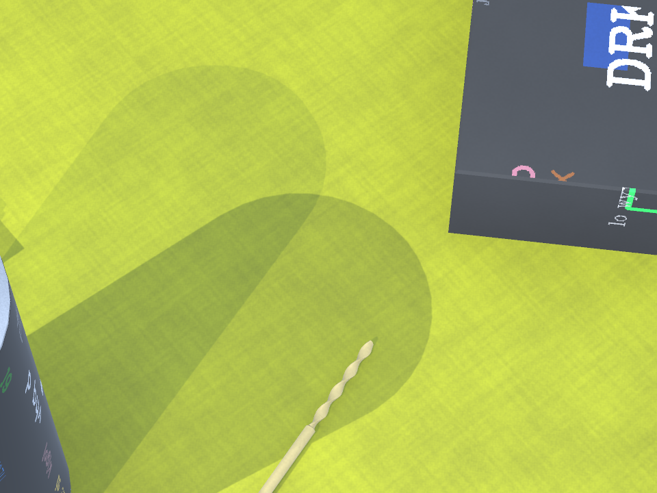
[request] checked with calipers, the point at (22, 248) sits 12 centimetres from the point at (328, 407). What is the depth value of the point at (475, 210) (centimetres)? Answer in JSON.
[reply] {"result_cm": 61.8}
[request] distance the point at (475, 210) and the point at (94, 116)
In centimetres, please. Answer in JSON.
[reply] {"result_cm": 14.2}
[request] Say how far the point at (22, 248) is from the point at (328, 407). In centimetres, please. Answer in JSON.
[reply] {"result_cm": 12}
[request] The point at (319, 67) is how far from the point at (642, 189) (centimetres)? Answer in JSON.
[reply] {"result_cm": 13.6}
